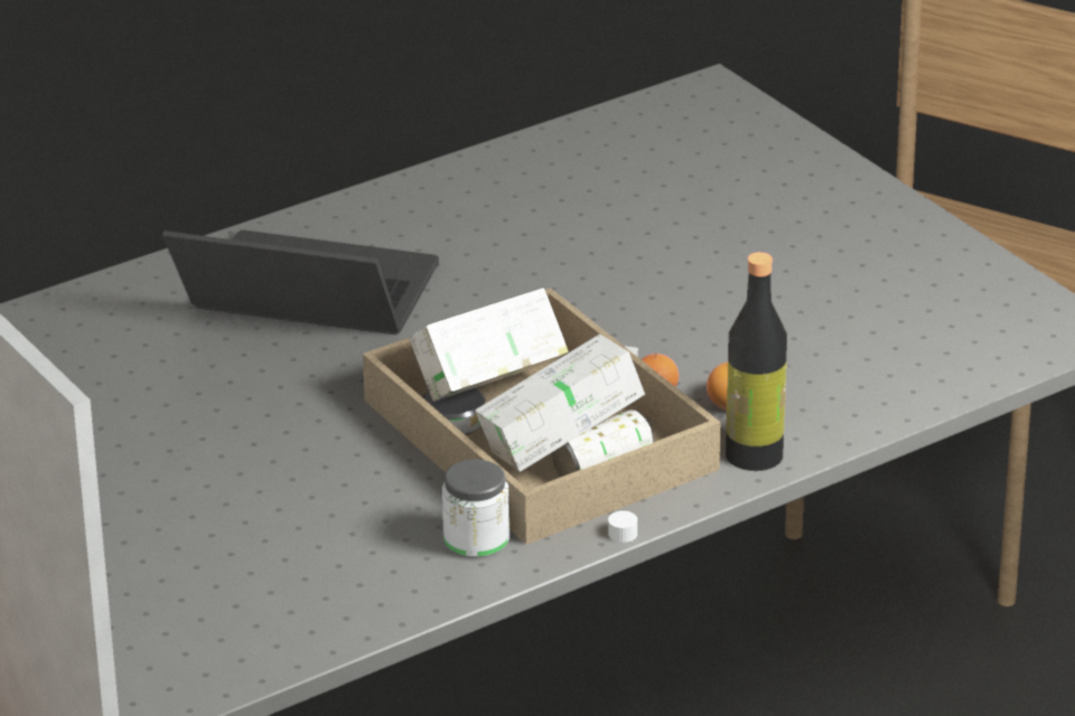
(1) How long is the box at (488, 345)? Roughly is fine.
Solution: Looks like 0.2 m.
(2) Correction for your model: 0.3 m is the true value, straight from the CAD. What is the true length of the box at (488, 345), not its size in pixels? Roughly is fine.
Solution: Using the given value, 0.3 m.
